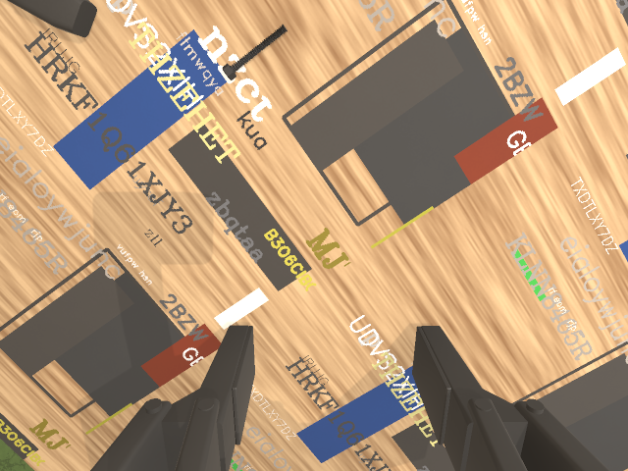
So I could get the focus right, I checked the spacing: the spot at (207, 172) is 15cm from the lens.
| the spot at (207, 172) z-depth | 15cm |
